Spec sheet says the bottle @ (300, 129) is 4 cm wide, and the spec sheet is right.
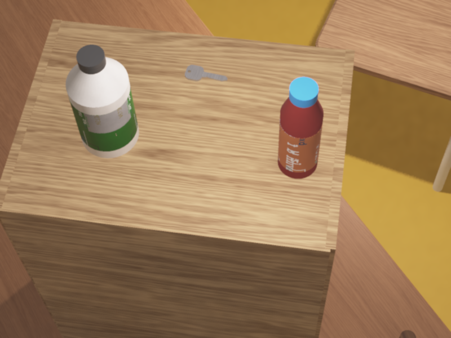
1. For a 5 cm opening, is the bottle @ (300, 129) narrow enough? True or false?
True
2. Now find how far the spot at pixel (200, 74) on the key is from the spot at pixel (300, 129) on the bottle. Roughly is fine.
Straight line: 19 cm.
